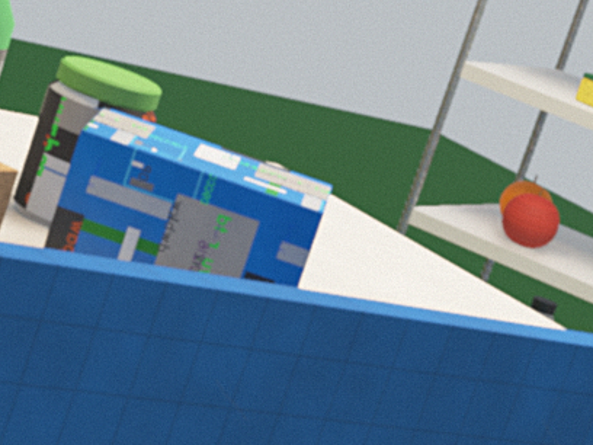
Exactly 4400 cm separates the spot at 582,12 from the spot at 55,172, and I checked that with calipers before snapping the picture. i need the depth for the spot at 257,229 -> 160 cm.
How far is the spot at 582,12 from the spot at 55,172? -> It looks closer to 164.5 cm, so I'd double-check that 4400 cm.
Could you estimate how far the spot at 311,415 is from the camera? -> 107.5 cm.
